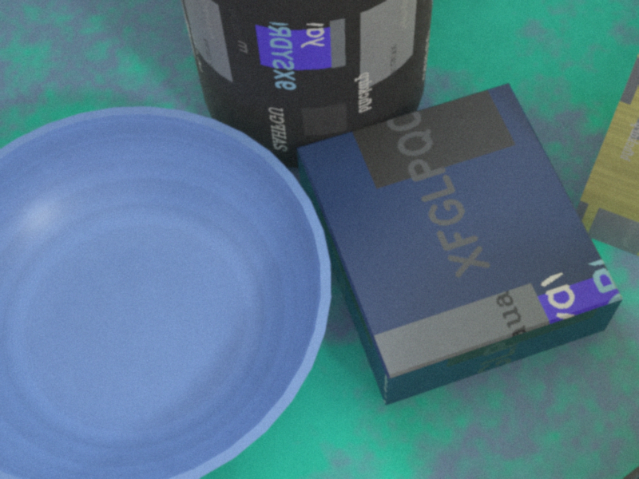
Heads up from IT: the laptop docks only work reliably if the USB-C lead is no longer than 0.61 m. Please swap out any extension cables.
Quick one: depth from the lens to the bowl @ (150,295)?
0.331 m
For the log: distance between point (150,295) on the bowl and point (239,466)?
0.064 m
